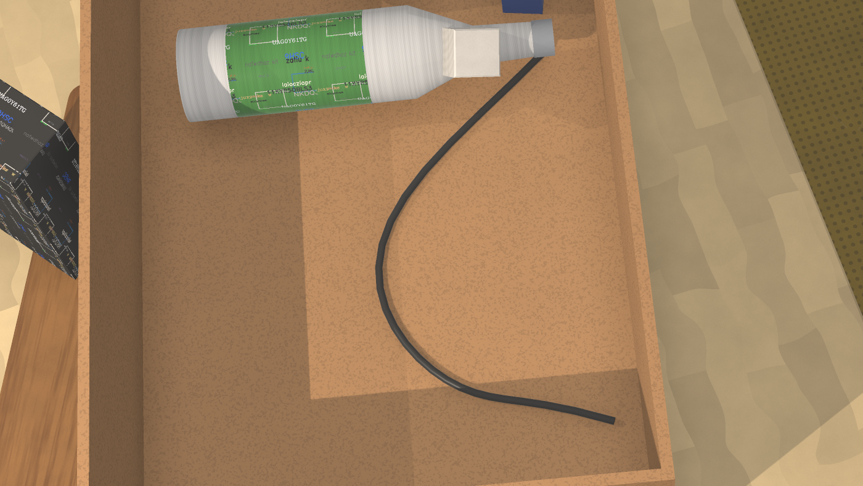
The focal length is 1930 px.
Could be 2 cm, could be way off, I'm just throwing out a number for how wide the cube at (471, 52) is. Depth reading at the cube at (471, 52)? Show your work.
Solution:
True size ≈ 4.5 cm
Edges: (443, 52), (499, 51)
Size in the image = √((499 - 443)² + (52 - 51)²) = 56 px
Distance = focal length × true size / size in the image = 1930 × 4.5 / 56 = 155.1 cm
